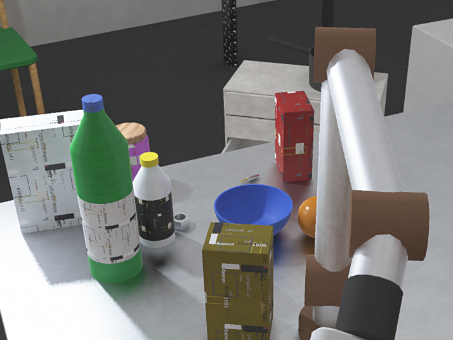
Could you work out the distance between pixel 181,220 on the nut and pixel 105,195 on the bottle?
237 millimeters.
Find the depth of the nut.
1338 millimeters.
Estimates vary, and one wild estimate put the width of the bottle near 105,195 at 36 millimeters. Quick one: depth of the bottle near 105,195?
1123 millimeters.
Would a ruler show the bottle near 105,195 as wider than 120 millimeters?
No.
